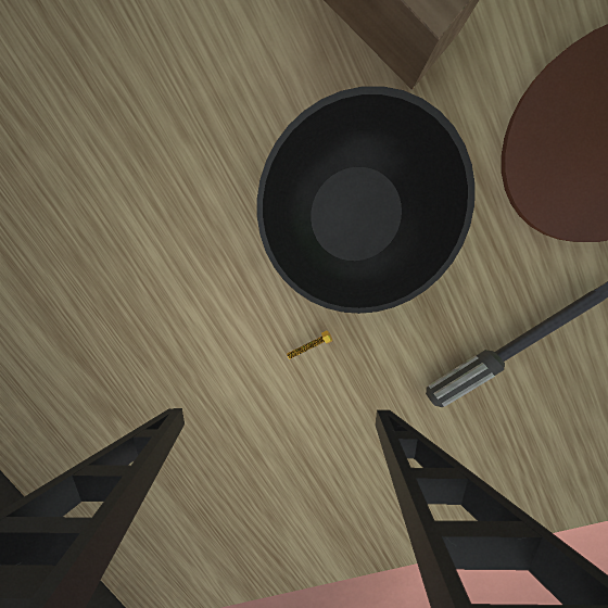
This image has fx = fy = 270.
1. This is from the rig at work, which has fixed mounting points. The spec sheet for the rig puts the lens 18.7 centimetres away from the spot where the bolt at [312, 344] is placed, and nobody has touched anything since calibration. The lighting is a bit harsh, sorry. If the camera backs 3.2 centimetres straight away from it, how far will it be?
Going by the figure you gave, it's 21.9 centimetres.
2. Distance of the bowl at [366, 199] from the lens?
The depth is 16 centimetres.
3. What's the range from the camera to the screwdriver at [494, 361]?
16.5 centimetres.
